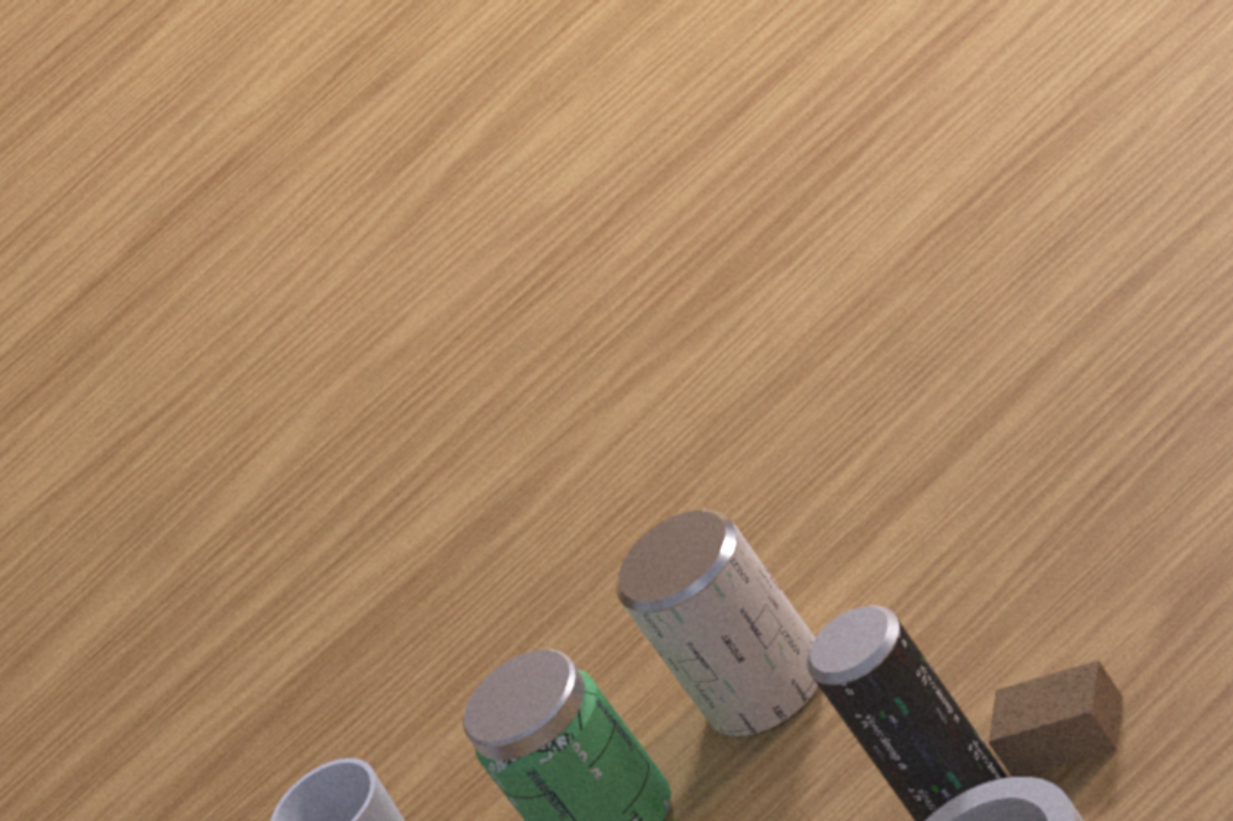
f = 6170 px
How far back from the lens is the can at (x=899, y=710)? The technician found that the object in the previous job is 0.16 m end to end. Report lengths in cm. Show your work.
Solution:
Real span ≈ 11.3 cm
Edge pixels: (834, 618), (957, 795)
Span in pixels = √((957 - 834)² + (795 - 618)²) = 216 px
Distance from the camera = focal length · real span / span in pixels = 6170 · 11.3 / 216 = 322.8 cm
